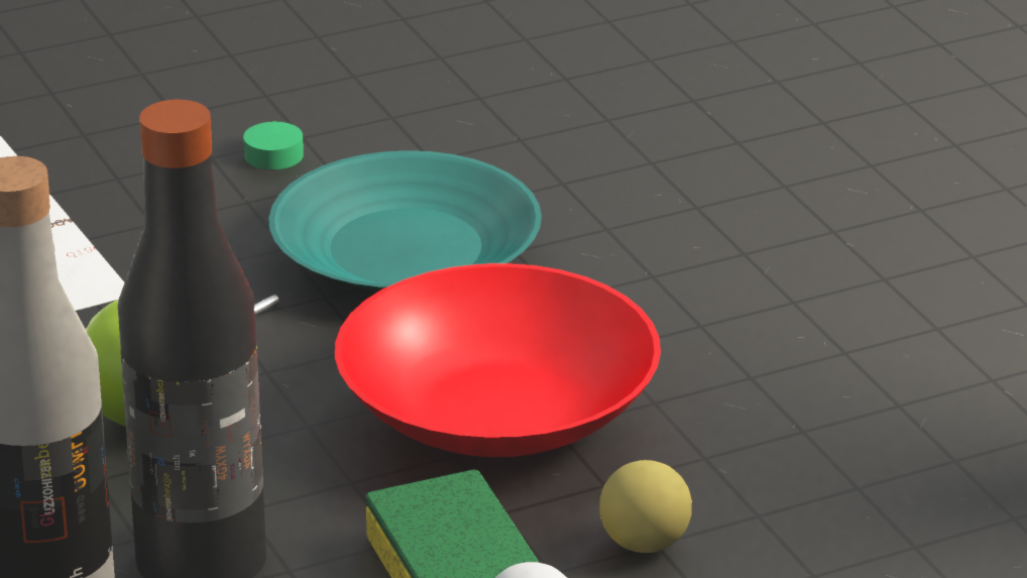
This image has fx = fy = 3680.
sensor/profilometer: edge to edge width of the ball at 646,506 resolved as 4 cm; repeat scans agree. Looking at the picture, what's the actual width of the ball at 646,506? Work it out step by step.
Actual size ≈ 4.0 cm (your figure)
There's nothing to calculate: the width is 4.0 cm.
